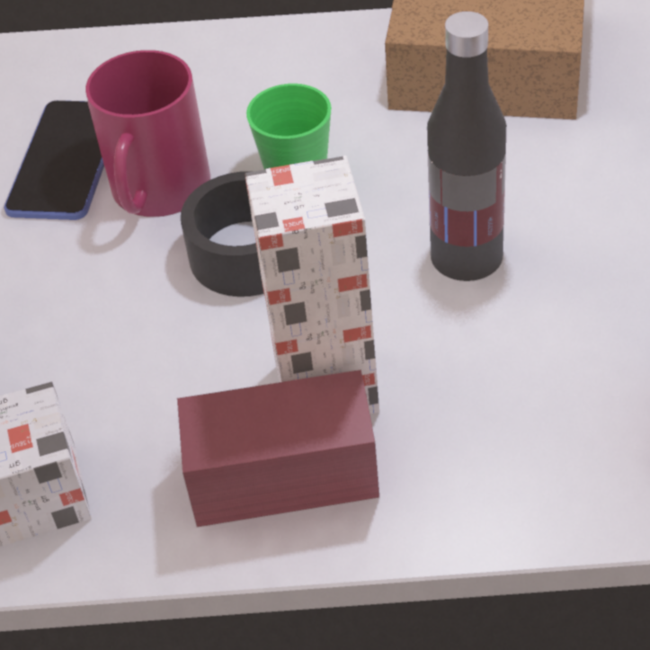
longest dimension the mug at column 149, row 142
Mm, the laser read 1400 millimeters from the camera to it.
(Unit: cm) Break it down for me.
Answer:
Depth = 140.0 cm (given)
Endpoints: (130, 51), (171, 214)
Size in the image = sqrt((171 - 130)^2 + (214 - 51)^2) = 168 px
Focal length: about 1380 px
Physical size = depth * size in the image / focal length = 140.0 * 168 / 1380 = 17.0 cm
